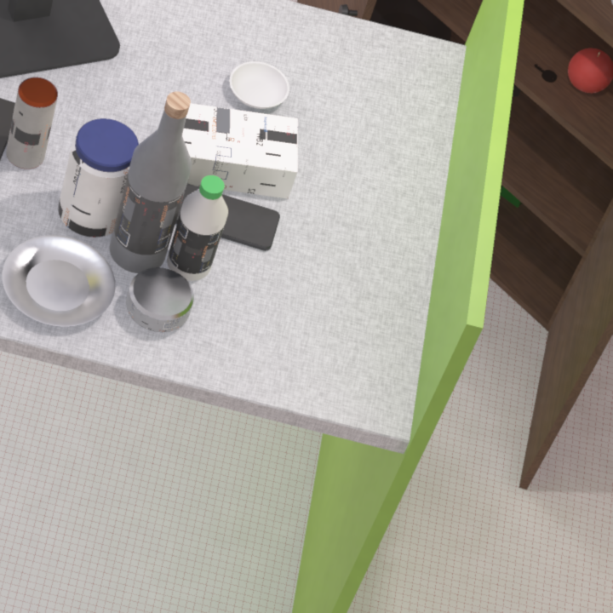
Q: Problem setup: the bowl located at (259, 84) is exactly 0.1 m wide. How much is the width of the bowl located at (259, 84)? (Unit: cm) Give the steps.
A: Physical size: about 10.0 cm (as stated)
So the width is 10.0 cm.
